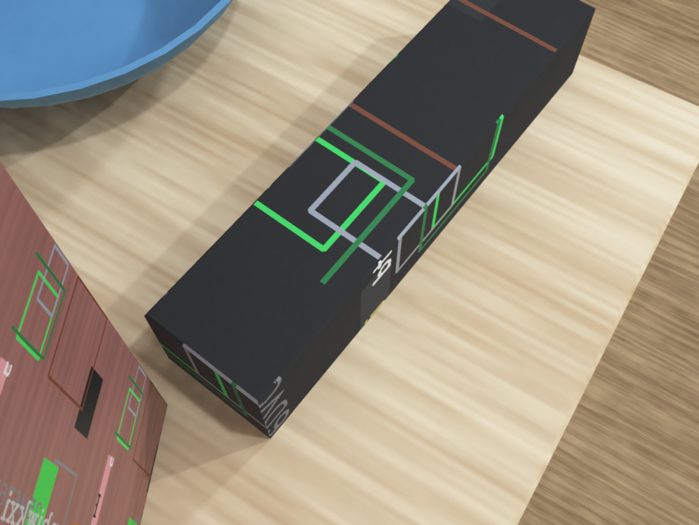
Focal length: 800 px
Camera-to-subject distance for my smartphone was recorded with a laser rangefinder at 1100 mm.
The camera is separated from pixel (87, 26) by 339 mm.
